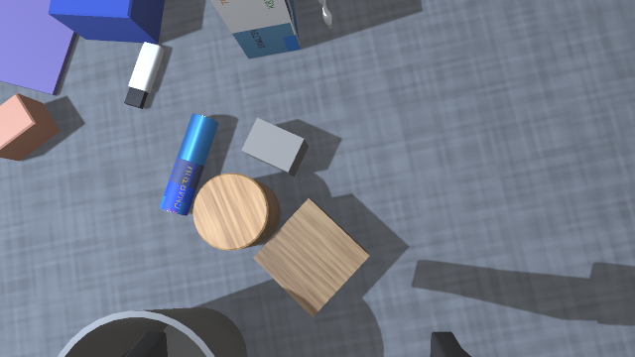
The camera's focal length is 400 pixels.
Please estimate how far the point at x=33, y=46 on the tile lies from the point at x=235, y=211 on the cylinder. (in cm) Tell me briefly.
~20.8 centimeters
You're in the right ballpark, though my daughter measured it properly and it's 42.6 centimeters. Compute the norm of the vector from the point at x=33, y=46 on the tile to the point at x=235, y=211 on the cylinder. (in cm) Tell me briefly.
The answer is 42.6 centimeters.
